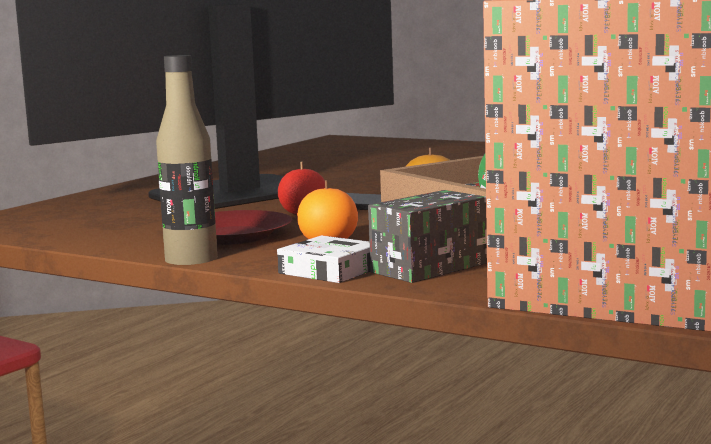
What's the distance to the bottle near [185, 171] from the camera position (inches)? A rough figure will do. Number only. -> 49
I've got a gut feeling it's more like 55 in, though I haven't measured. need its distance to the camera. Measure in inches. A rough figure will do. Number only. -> 49
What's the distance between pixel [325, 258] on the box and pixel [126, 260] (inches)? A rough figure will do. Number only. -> 11
